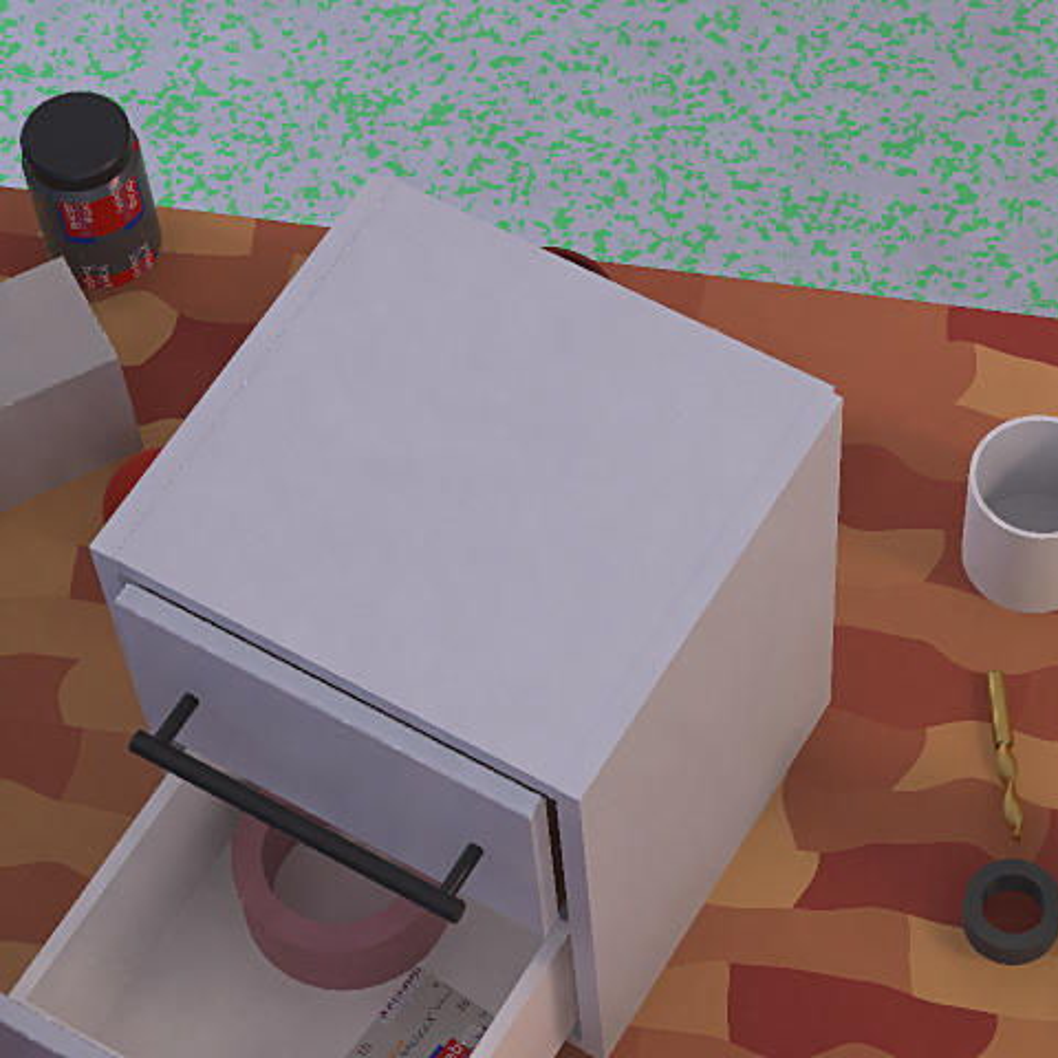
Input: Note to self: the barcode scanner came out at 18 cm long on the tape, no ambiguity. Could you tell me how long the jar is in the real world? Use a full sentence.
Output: Along its longest axis, the jar measures 12 cm.
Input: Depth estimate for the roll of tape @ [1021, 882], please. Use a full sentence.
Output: Relative to the camera, the roll of tape @ [1021, 882] sits at a depth of 176 cm.
